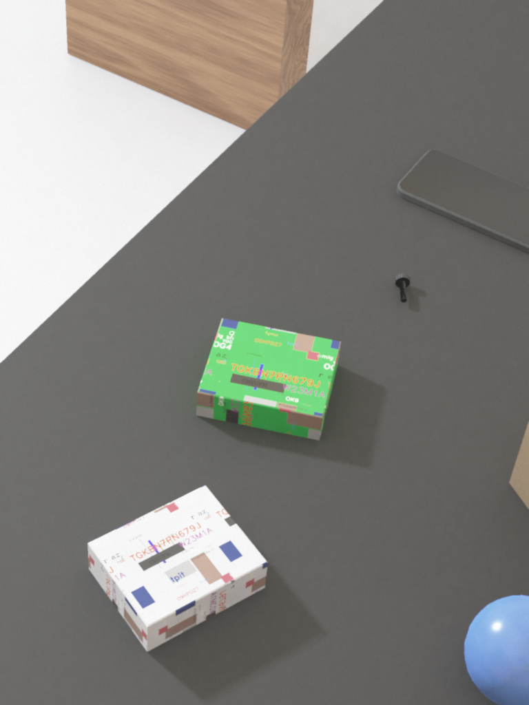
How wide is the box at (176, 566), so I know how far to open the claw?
approx. 92 mm

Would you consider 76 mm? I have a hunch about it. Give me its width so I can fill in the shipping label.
approx. 92 mm

